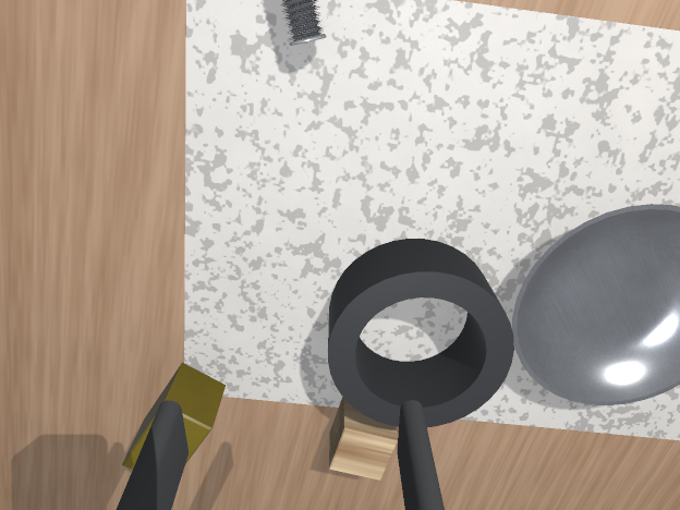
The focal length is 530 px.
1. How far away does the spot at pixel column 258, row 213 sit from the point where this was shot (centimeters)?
Approx. 32.1 centimetres.
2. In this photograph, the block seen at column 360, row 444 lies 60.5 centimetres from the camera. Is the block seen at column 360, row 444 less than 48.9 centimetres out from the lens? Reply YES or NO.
NO.
